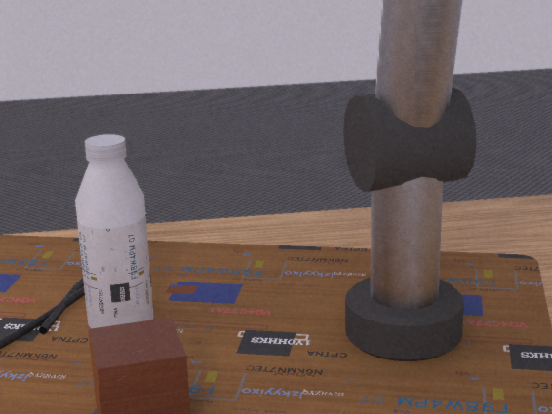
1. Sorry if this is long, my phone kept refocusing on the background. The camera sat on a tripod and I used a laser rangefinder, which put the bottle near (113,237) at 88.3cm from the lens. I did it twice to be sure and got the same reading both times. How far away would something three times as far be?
Going by the figure you gave, it's 264.9cm.
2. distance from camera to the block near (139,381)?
It's 73.8cm away.
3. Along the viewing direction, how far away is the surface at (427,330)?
It's 84.4cm away.
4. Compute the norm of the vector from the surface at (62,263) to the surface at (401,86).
46cm
